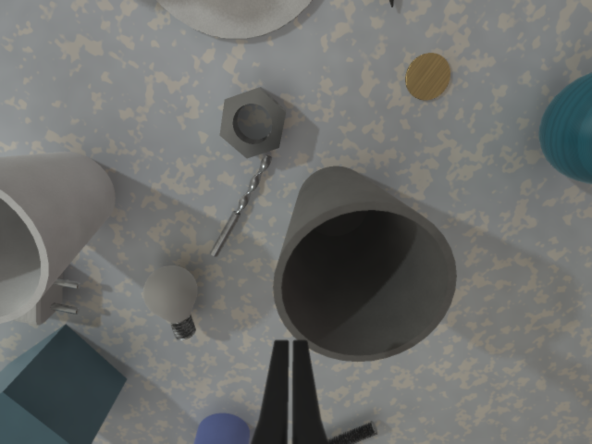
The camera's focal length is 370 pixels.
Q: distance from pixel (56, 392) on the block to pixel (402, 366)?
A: 22.9 cm
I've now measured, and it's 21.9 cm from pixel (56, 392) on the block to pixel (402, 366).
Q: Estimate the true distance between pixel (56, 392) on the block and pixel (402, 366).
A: 21.9 cm
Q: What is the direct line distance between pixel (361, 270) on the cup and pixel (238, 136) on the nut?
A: 9.2 cm
